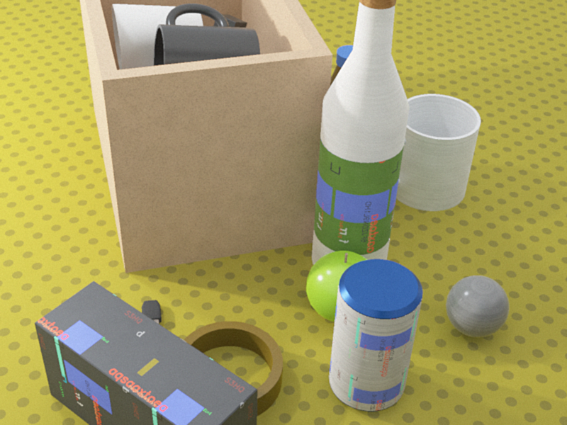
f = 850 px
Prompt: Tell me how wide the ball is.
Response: Probably around 5.5 centimeters.

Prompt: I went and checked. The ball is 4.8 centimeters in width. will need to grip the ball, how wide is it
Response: 4.8 centimeters

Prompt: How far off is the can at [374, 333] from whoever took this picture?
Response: The camera is 57.1 centimeters from the can at [374, 333].

